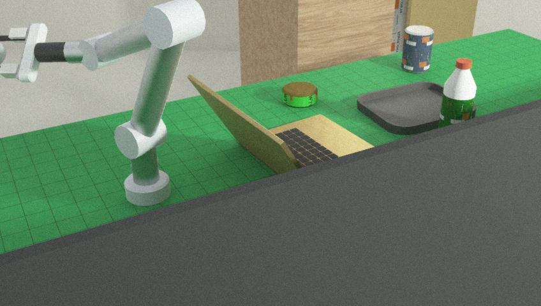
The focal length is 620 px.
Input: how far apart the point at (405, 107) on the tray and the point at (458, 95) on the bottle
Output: 0.22 meters
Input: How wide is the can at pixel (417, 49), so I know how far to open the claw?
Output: 0.07 meters
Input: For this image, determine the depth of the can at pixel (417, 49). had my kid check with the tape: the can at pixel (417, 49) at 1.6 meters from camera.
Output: 1.6 meters
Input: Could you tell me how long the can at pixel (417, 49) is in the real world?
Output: 0.12 meters
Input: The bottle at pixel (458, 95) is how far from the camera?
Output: 1.23 meters
